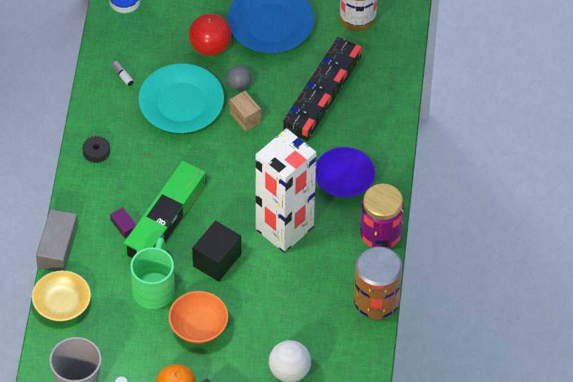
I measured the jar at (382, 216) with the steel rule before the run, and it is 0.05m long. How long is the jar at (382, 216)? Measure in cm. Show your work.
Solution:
True size ~ 5.0 cm, as given
Answer: 5.0 cm
